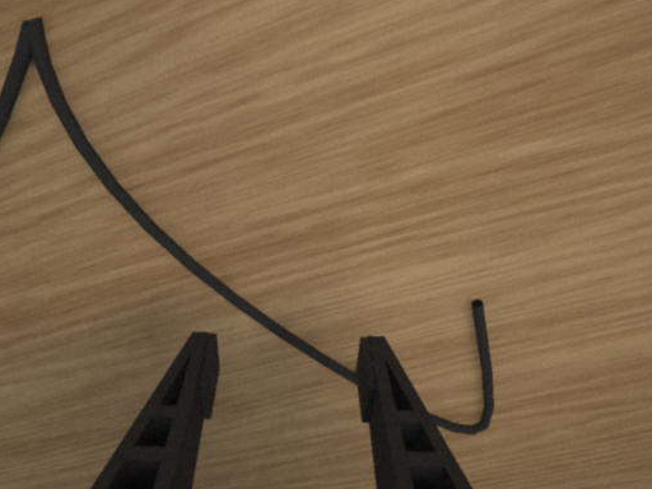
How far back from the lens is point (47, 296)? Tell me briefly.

The distance from the camera to point (47, 296) is 17.9 centimetres.

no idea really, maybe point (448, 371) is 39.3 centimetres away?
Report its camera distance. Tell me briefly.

The range from the camera to point (448, 371) is 21.3 centimetres.

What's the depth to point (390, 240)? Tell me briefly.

The distance between the lens and point (390, 240) is 17.1 centimetres.

